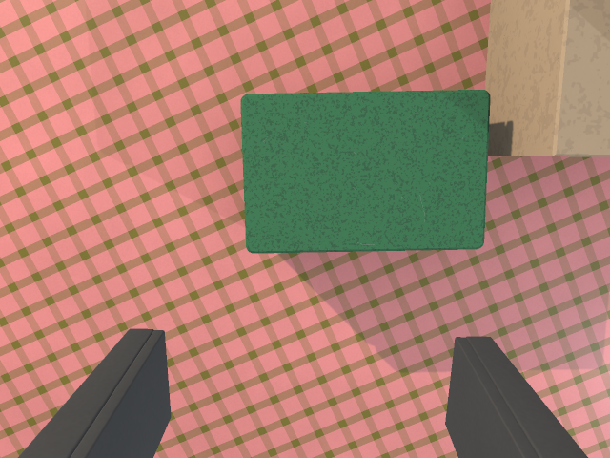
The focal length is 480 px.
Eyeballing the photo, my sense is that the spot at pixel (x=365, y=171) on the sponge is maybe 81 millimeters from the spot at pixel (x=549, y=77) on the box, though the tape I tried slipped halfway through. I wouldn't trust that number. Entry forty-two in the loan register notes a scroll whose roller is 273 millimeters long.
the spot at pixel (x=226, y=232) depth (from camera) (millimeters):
218
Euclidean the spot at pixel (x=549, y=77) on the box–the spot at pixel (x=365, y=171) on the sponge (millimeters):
66
